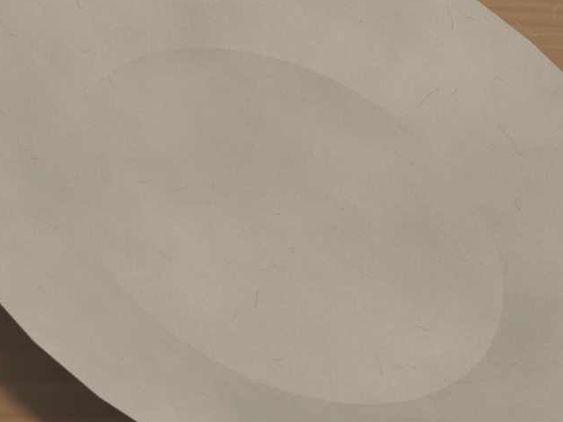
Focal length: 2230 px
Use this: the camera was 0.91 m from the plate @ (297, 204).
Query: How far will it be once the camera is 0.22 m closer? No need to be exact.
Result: It works out to 0.69 m.
